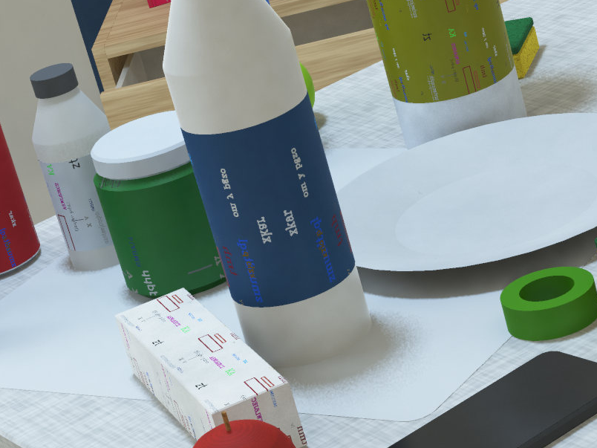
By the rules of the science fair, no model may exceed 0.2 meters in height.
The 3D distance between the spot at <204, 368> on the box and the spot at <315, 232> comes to 0.11 meters.
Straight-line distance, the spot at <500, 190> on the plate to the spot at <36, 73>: 0.32 meters.
